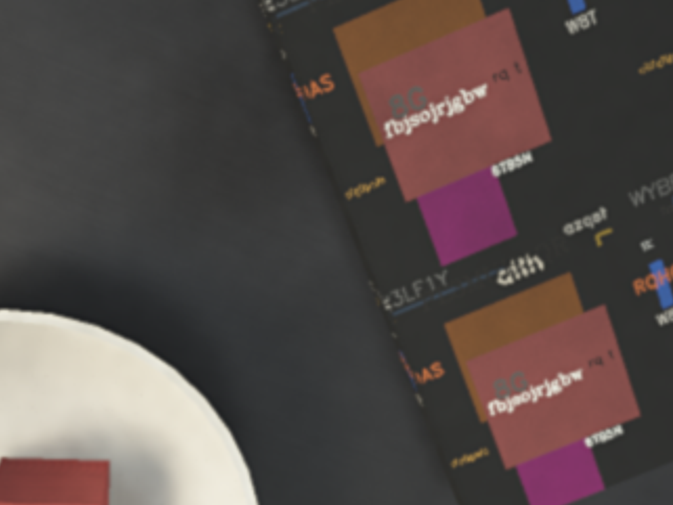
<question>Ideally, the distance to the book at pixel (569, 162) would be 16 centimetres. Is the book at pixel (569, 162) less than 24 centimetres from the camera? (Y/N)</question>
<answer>N</answer>
